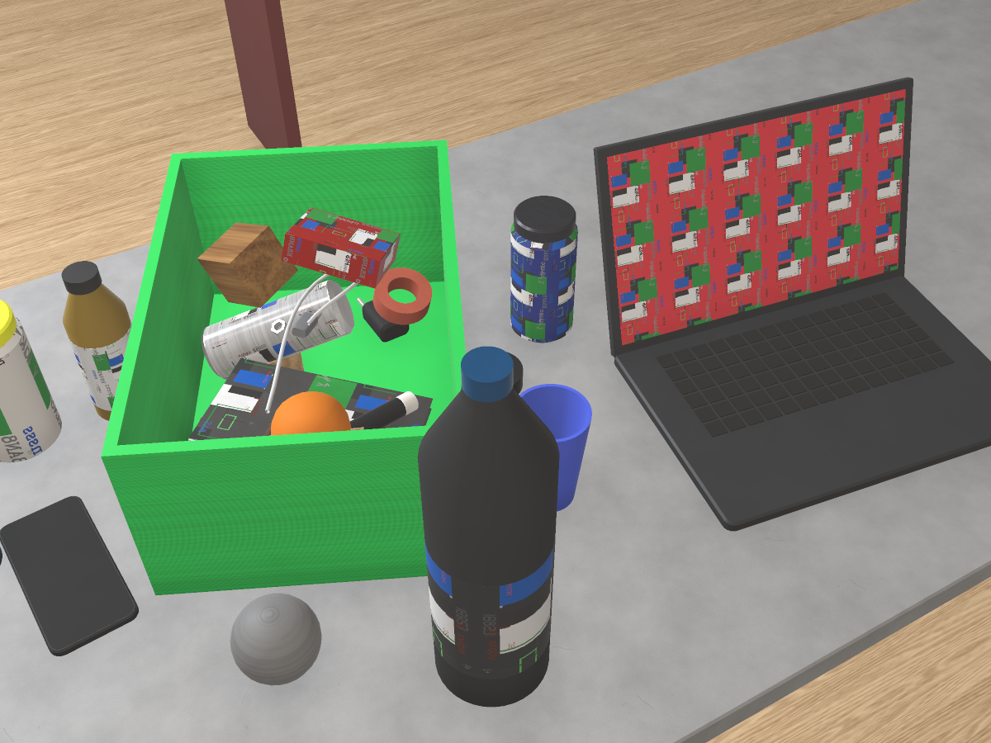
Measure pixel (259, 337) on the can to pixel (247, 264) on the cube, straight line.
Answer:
It's about 2.6 in.
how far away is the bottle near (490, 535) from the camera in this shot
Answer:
About 26.1 in from the camera.
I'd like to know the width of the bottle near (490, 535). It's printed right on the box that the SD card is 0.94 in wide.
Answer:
Looks like 3.3 in.
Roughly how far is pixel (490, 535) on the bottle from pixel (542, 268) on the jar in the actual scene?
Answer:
roughly 16 in
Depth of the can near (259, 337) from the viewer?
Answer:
39.1 in from the camera.
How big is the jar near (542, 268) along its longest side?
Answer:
Roughly 5.7 in at its longest.
